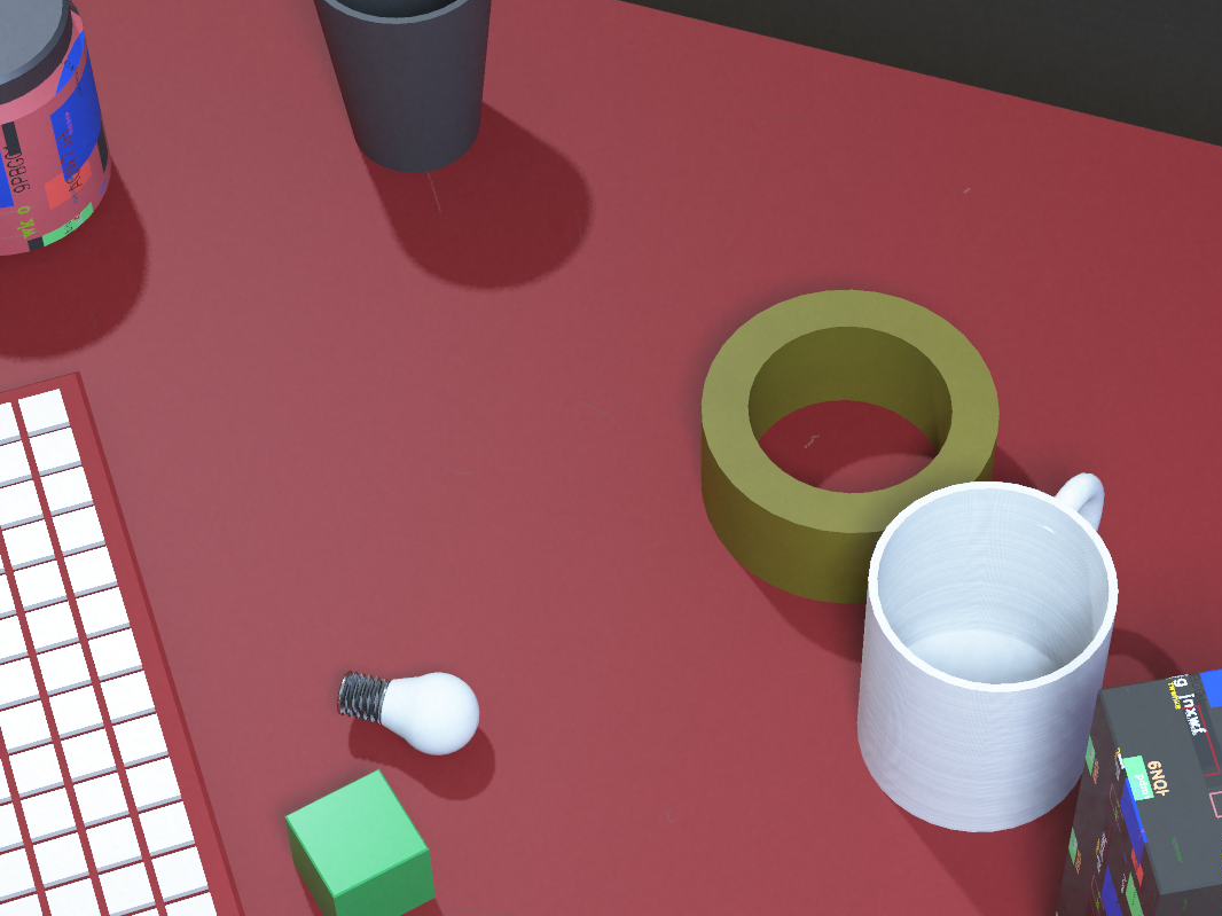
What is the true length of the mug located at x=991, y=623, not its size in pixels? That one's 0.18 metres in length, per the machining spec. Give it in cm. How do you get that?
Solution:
Real size ≈ 18.0 cm (your figure)
Answer: 18.0 cm
